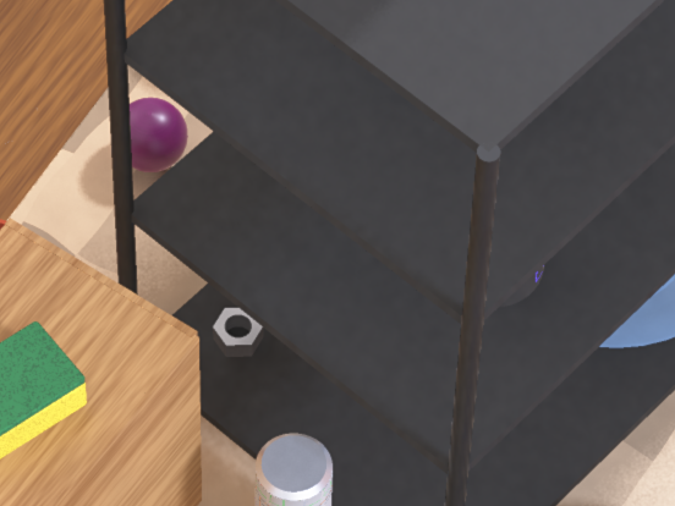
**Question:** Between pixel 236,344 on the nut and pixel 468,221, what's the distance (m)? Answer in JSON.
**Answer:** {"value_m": 0.41}

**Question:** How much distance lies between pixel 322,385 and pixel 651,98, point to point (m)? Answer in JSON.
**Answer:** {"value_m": 0.43}

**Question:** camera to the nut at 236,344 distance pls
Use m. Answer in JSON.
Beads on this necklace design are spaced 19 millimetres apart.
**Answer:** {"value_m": 2.82}

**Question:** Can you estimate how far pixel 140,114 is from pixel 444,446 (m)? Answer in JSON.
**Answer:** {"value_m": 0.45}

